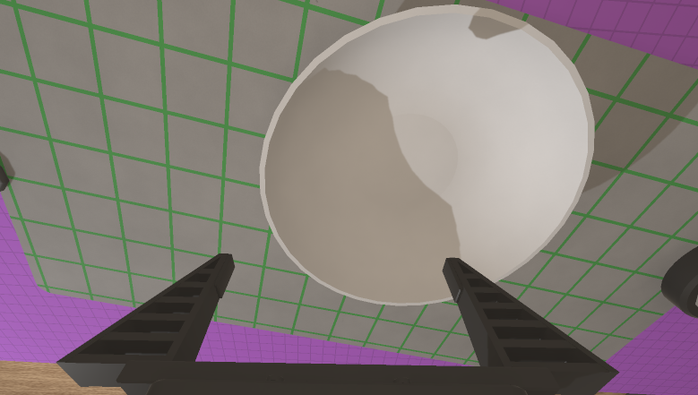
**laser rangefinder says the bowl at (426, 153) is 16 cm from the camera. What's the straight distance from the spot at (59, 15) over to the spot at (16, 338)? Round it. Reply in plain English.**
29 cm

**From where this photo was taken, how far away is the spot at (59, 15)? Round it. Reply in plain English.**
The camera is 13 cm from the spot at (59, 15).

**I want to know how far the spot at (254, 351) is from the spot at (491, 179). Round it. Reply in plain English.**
I get 24 cm.

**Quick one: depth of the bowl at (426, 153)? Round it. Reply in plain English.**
Depth: 16 cm.

